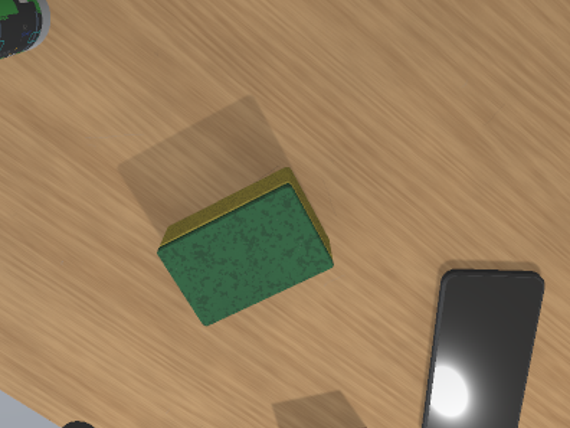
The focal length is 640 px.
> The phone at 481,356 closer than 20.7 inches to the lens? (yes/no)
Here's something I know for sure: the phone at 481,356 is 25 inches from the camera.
No.
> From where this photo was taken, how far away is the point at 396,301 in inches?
24.6
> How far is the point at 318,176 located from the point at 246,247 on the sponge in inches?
3.8
